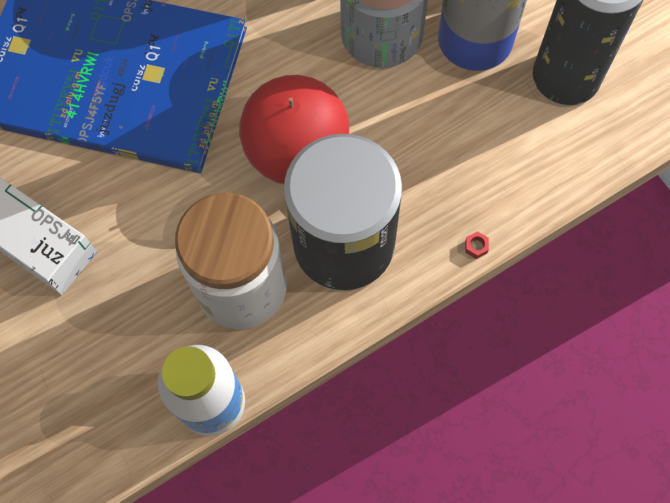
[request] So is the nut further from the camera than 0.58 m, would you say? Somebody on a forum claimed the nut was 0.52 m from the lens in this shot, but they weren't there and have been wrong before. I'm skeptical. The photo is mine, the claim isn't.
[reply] Yes.
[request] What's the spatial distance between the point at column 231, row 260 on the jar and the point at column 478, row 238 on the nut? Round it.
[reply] 0.2 m.
